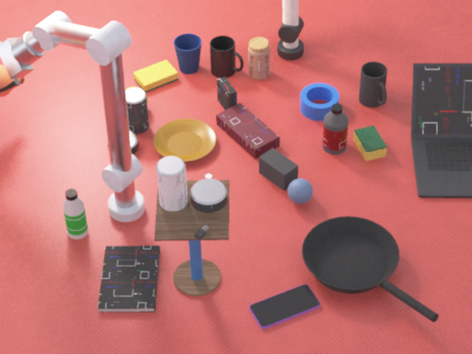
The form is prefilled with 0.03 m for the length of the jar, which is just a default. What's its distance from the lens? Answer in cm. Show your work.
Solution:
Physical size ≈ 12.5 cm
Opposite edges: (258, 37), (258, 79)
Size in the image = 79 - 37 = 42 px
Focal length ≈ 1100 px
Distance from the camera = focal length × physical size / size in the image = 1100 × 12.5 / 42 = 327.4 cm
